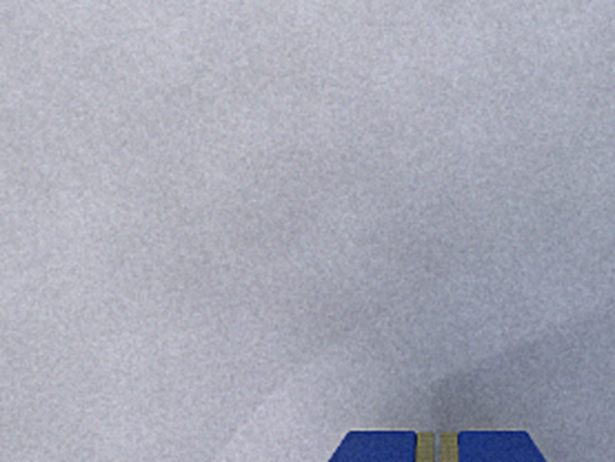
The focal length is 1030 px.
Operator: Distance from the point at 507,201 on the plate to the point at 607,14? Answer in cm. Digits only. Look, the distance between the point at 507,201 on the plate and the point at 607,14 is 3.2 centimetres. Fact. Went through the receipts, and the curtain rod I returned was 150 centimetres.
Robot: 3.2
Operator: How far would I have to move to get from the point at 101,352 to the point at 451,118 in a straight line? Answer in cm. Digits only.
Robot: 6.5
